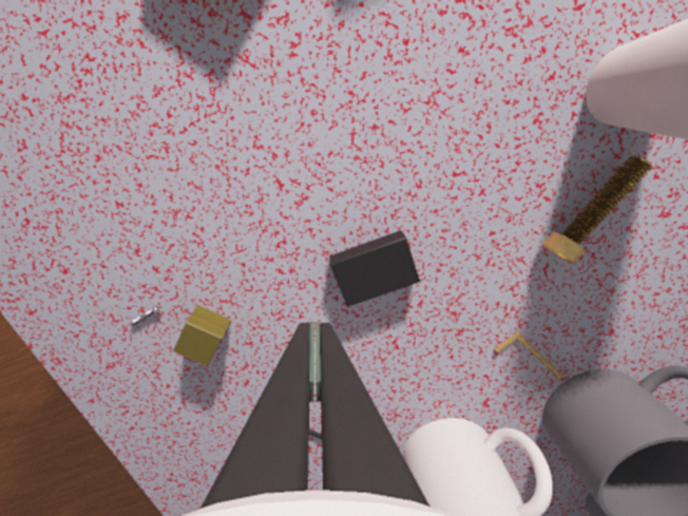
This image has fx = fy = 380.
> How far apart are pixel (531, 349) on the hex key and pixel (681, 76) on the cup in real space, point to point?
about 21.4 centimeters
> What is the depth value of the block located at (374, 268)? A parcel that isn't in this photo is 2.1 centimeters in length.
about 28 centimeters
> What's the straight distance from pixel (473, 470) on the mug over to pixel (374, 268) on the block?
about 17.9 centimeters
